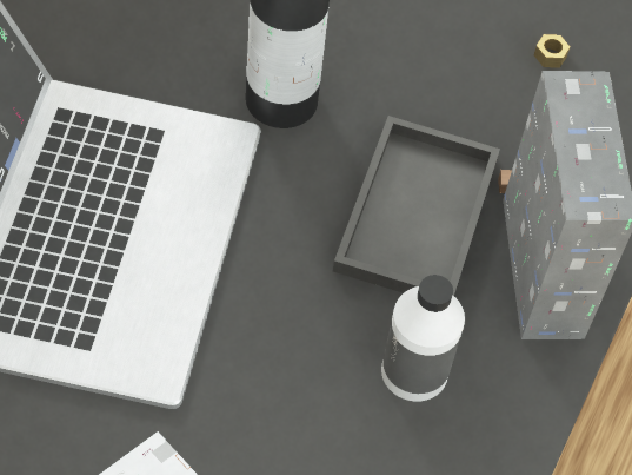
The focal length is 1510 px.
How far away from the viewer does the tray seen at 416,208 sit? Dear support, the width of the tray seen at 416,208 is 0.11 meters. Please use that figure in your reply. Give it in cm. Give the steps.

Real span = 11.0 cm (from the question)
Endpoints: (359, 192), (475, 228)
Apparent span = √((475 − 359)² + (228 − 192)²) = 121 px
Depth = focal length × real span / apparent span = 1510 × 11.0 / 121 = 137.3 cm
